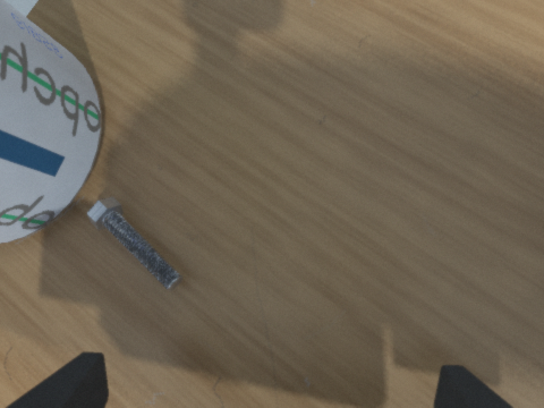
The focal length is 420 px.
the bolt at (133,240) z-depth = 0.128 meters.
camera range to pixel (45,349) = 0.135 meters.
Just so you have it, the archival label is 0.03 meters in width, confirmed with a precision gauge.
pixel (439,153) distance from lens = 0.122 meters.
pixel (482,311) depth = 0.113 meters.
